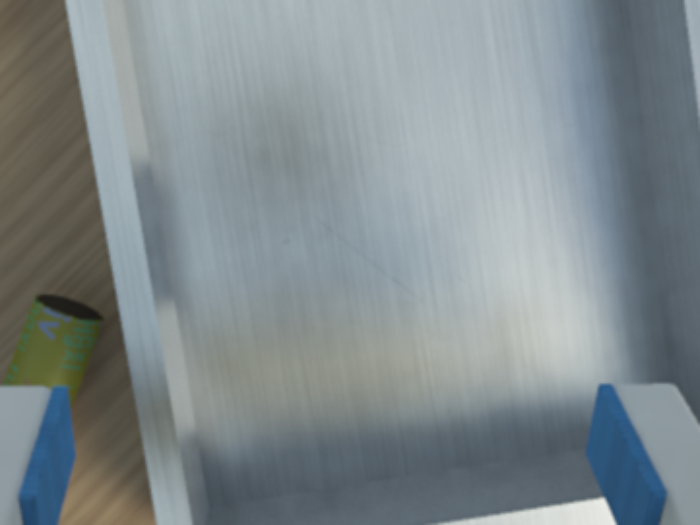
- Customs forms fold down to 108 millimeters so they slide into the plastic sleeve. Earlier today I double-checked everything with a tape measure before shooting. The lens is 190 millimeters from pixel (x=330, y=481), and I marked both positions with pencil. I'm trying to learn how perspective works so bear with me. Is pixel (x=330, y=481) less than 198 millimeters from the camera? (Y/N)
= Y.
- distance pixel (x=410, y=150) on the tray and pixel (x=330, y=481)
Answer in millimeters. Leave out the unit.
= 66
